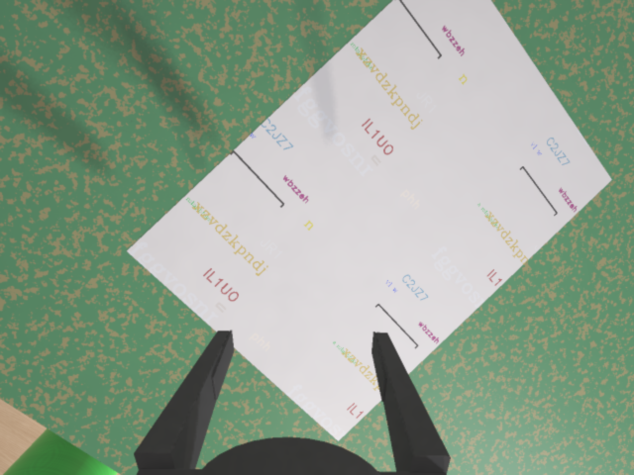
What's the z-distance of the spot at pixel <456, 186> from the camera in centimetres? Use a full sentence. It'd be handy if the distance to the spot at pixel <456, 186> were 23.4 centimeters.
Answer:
The distance between the lens and the spot at pixel <456, 186> is 23.8 centimeters.
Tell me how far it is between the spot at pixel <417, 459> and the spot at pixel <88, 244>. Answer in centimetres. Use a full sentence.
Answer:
From the spot at pixel <417, 459> to the spot at pixel <88, 244> it is 21.9 centimeters.
